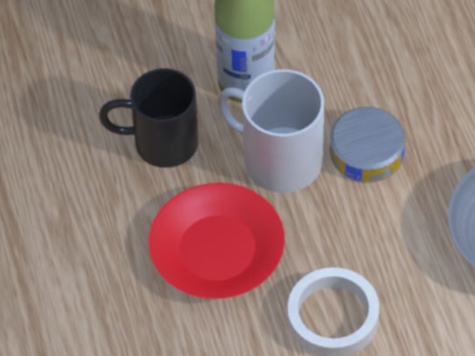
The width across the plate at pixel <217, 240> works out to 0.15 metres.
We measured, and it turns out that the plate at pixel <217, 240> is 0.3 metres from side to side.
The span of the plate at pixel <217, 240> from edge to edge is 0.3 metres.
